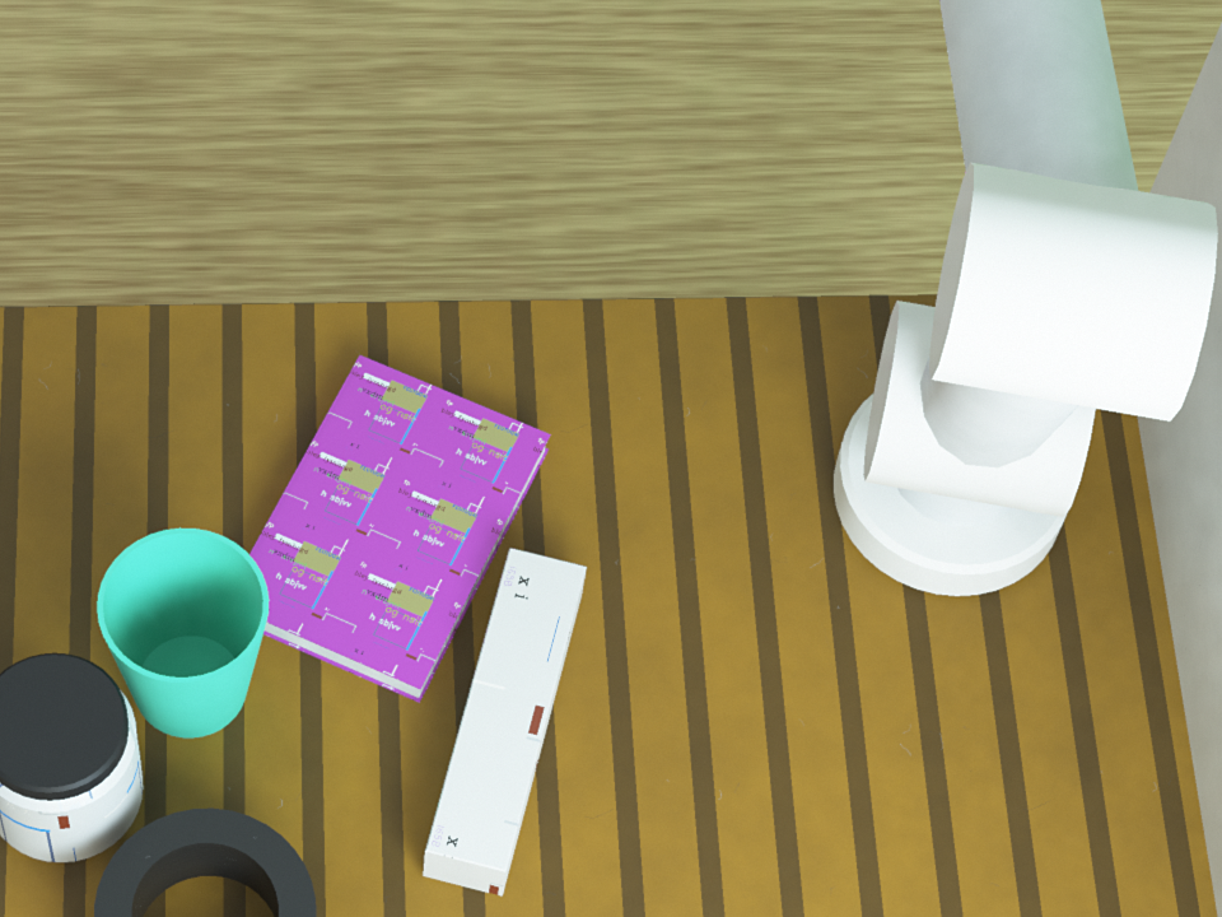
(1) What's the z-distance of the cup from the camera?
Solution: approx. 1.74 m
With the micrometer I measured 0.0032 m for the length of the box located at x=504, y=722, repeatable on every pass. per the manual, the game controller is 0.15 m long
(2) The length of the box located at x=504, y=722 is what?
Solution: Roughly 0.19 m. The 0.0032 m figure must have the wrong number or unit.
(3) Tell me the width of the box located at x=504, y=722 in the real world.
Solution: approx. 0.04 m
